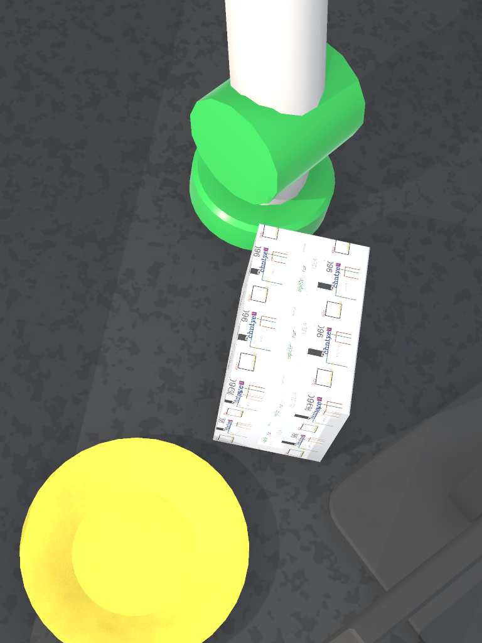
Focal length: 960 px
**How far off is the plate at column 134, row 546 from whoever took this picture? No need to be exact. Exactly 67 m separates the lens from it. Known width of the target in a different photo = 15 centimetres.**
That 67 m doesn't fit this picture. I'd estimate 67 centimetres.

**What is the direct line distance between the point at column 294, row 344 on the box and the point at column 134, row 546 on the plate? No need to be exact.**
around 18 centimetres

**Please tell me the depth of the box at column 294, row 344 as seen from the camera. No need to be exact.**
around 65 centimetres

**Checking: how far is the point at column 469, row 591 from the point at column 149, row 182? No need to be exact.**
around 41 centimetres

